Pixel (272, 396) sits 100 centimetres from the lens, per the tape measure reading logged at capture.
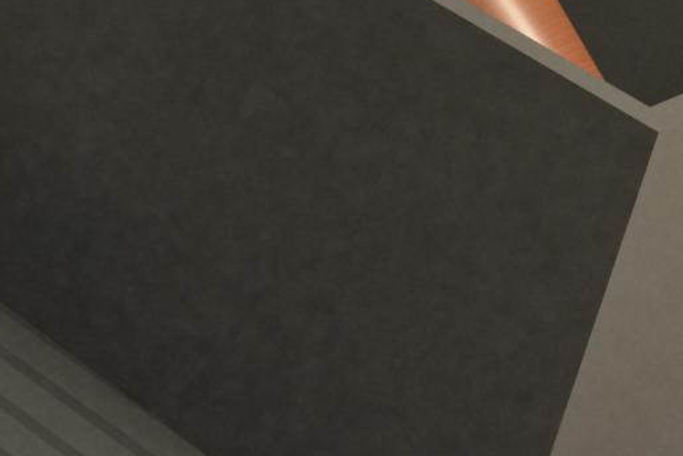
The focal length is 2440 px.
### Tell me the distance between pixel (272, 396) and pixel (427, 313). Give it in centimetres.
9.8

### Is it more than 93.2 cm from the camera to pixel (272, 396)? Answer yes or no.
Yes.

